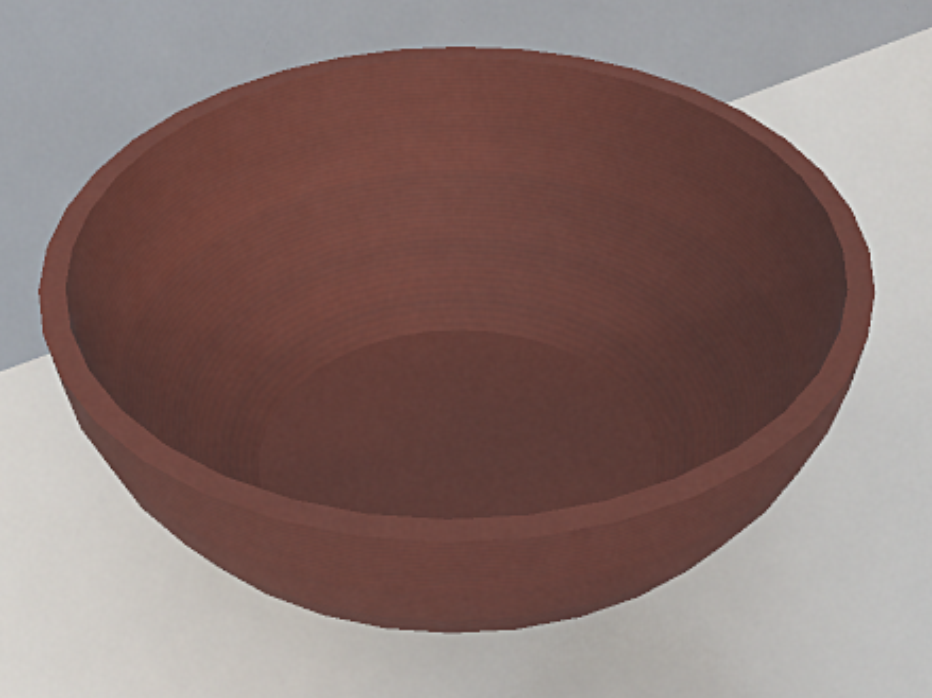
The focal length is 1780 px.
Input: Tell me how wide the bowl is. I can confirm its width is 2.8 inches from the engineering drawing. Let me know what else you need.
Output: 2.8 inches
